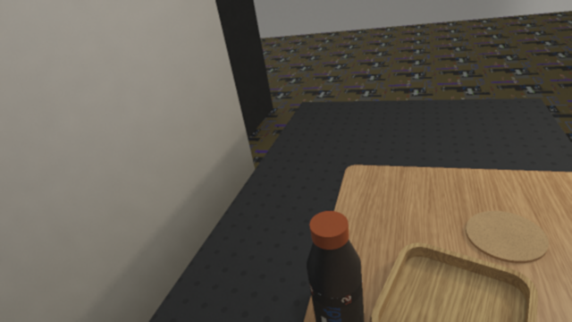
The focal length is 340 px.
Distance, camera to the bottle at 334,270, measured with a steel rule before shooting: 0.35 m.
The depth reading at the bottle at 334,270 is 0.35 m.
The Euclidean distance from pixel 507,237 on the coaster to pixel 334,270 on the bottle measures 0.349 m.
